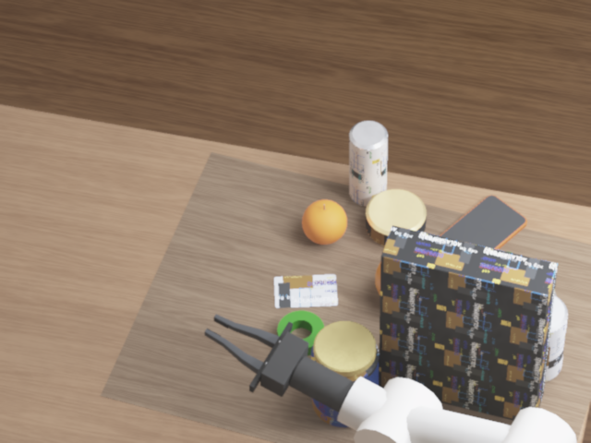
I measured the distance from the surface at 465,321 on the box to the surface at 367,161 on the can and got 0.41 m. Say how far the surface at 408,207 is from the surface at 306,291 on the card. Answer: ~0.21 m
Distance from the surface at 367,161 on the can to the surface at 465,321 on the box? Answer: 0.41 m
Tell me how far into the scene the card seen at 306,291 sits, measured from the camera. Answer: ~3.79 m
